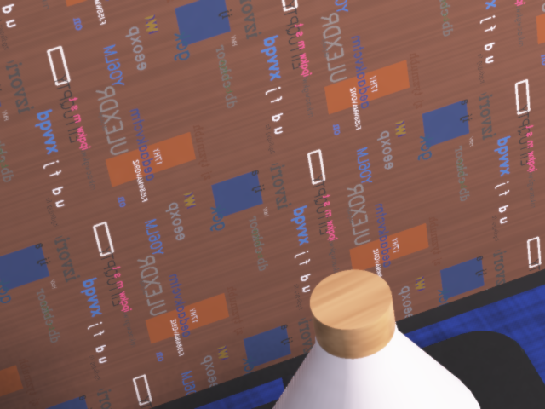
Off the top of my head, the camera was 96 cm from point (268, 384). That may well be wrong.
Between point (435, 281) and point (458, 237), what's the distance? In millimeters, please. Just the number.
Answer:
27
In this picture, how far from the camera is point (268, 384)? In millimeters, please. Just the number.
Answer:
1224
